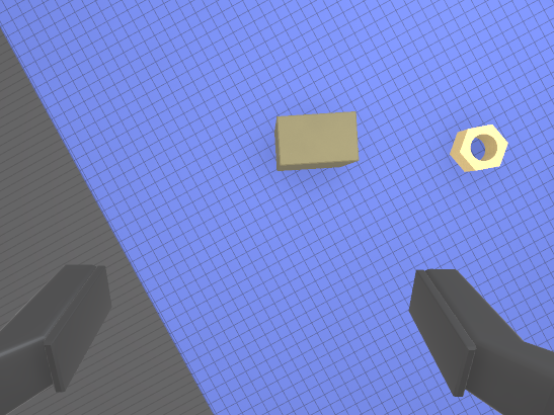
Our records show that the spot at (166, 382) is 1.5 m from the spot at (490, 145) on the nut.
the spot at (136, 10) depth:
0.501 m
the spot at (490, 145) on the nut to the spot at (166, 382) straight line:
1.5 m
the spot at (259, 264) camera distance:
0.517 m
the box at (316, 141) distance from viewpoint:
0.411 m
